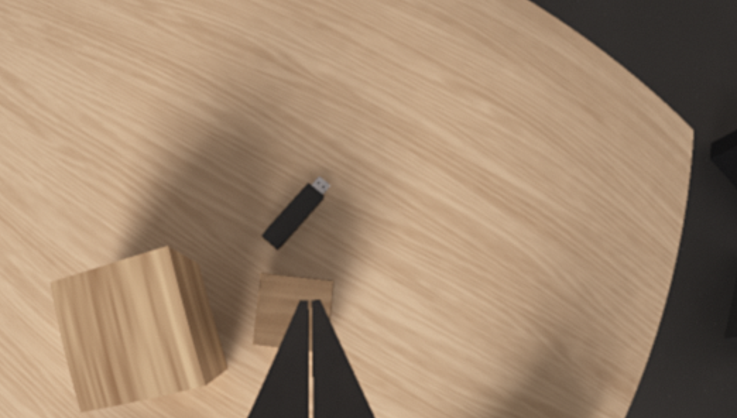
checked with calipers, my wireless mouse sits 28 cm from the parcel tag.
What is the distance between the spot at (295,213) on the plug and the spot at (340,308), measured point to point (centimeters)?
approx. 5.4 cm
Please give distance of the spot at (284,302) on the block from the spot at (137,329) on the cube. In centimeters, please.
approx. 6.3 cm
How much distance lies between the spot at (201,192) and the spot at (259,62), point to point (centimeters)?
approx. 8.8 cm
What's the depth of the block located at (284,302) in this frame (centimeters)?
approx. 17.7 cm
